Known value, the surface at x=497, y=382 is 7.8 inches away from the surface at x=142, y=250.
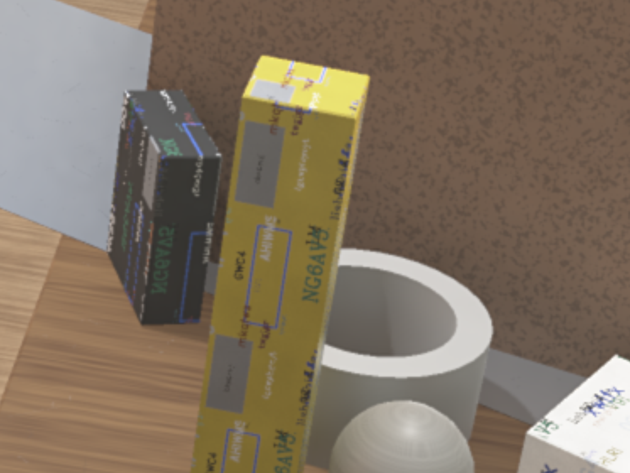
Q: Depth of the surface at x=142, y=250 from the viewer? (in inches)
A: Roughly 45.3 inches.
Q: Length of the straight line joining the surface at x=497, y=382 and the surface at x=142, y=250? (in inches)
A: 7.8 inches.
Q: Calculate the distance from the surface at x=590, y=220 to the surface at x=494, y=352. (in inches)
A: Roughly 3.8 inches.
